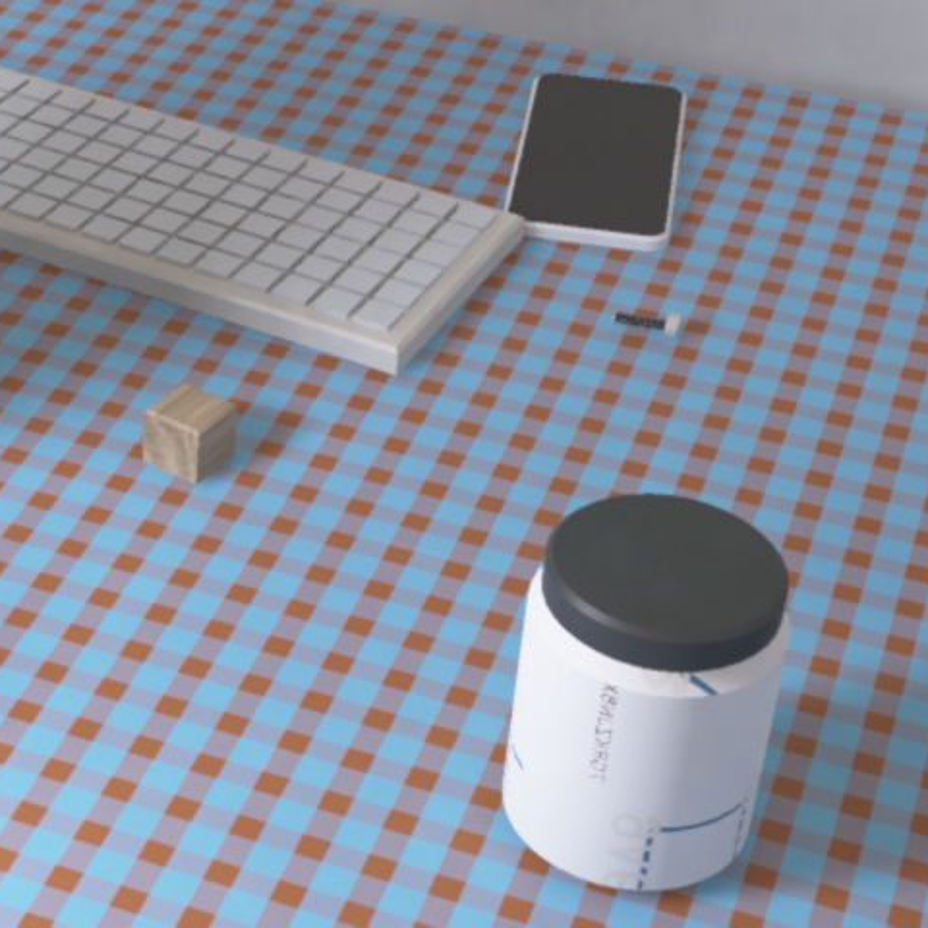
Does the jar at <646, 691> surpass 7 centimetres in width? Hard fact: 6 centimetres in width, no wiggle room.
no

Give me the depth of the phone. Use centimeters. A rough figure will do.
91

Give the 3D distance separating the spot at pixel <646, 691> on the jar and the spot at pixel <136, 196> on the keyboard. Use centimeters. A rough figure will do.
35

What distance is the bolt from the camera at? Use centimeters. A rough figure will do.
82

